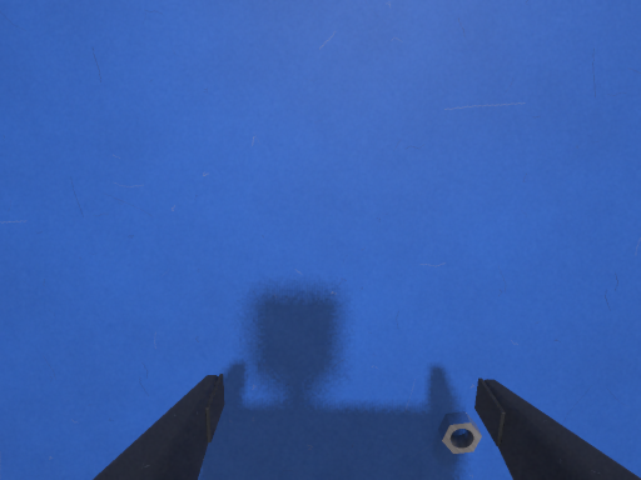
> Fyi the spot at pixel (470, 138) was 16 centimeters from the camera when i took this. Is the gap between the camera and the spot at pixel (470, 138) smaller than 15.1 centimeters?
no
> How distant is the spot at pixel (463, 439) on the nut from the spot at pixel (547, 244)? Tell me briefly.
Straight line: 9.8 centimeters.
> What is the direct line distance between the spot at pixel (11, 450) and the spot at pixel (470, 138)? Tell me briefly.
26.7 centimeters
